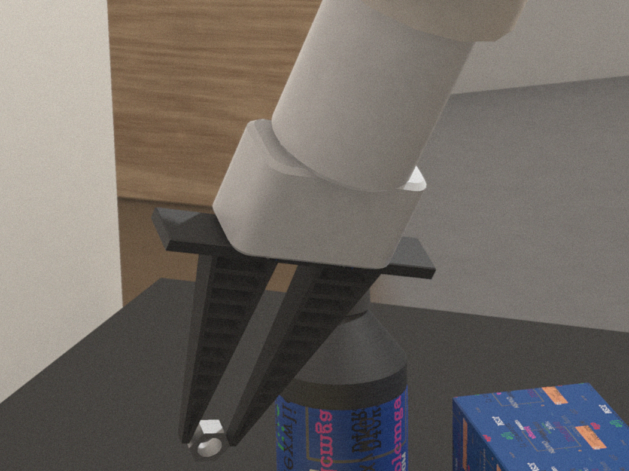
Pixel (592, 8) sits 419 cm from the camera.
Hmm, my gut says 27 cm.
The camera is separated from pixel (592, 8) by 419 cm.
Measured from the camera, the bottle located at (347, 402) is 103 cm away.
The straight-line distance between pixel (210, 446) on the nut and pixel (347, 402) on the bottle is 14 cm.
